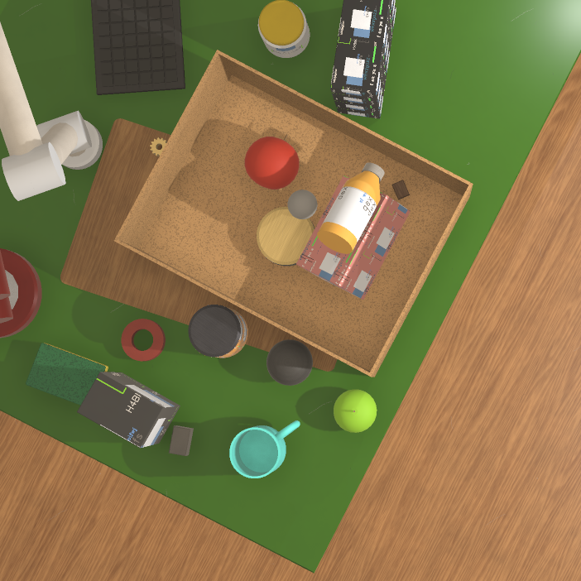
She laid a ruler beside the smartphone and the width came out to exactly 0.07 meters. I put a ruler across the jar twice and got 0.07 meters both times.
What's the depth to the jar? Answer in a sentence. The z-distance from the camera to the jar is 2.59 meters.
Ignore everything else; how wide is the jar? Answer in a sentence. For the jar, the width is 0.07 meters.
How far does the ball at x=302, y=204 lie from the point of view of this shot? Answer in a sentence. Relative to the camera, the ball at x=302, y=204 sits at a depth of 2.6 meters.
